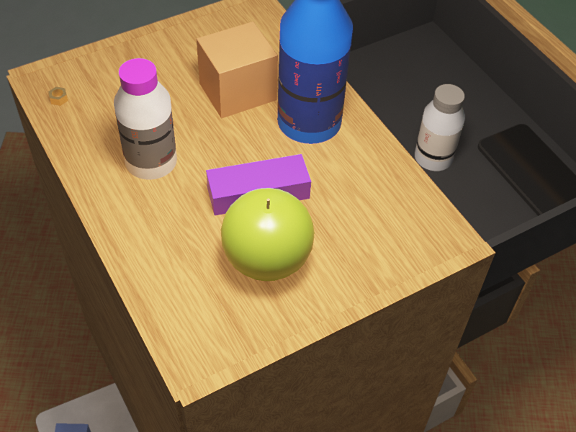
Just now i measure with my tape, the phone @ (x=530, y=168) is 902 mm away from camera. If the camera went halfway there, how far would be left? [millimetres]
451
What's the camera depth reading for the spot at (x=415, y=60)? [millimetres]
1015
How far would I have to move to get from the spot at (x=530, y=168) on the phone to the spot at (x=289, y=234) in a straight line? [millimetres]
382
